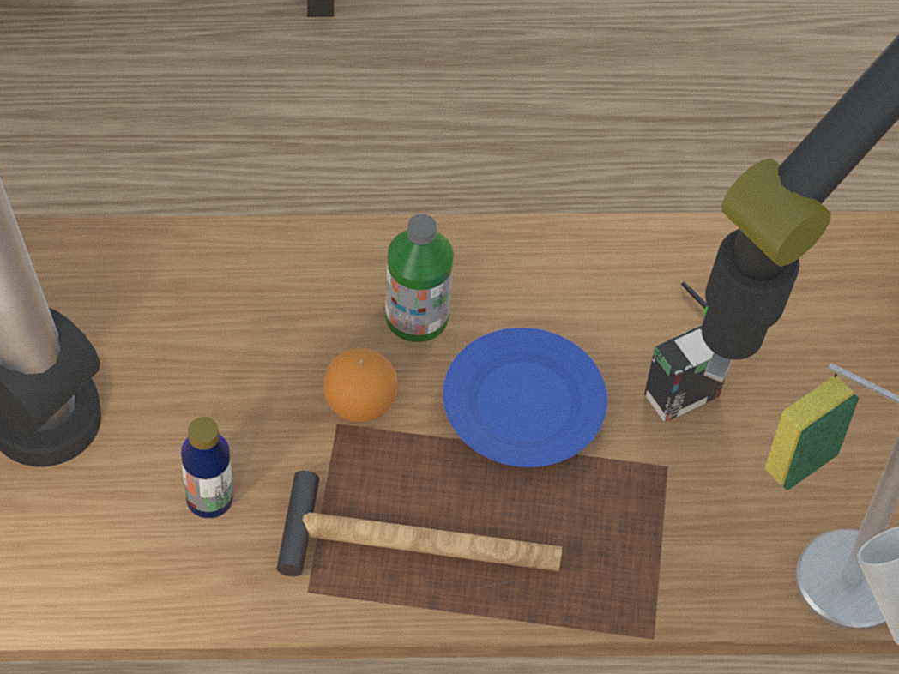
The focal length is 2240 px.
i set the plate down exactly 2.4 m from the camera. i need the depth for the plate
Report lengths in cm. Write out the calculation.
Distance from the camera ≈ 240.0 cm (your figure)
Answer: 240.0 cm
